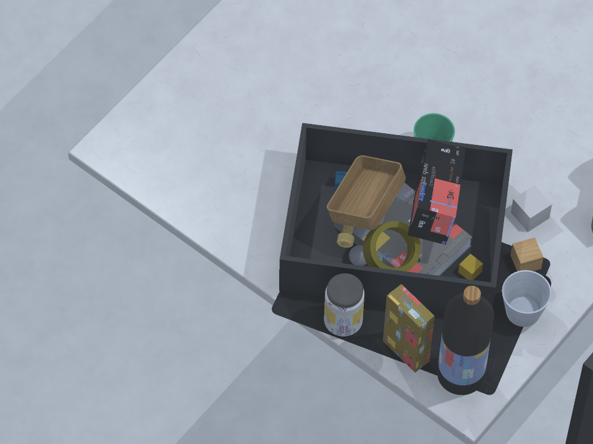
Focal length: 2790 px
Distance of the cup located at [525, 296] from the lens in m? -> ~5.23 metres
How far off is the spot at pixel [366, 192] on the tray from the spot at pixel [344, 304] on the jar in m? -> ~0.26 metres
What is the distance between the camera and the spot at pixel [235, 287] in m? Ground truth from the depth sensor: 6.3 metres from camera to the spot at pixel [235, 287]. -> 6.3 metres
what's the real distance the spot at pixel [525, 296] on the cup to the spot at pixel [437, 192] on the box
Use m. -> ~0.27 metres
